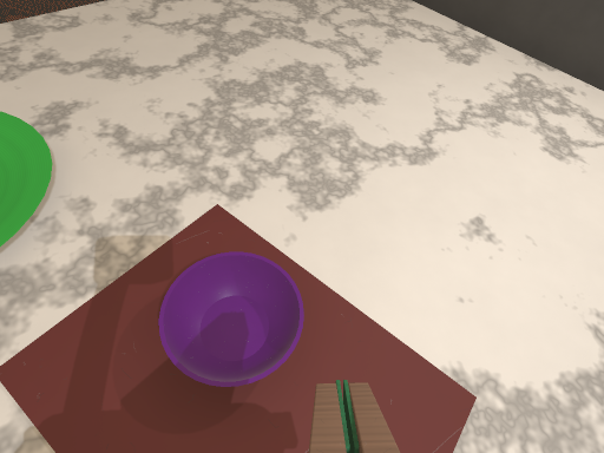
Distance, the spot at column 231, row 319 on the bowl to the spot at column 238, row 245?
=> 7.1 cm
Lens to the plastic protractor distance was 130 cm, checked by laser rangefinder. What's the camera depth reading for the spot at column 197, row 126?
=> 42 cm
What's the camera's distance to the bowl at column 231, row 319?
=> 28.1 cm
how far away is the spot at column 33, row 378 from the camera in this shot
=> 24.5 cm
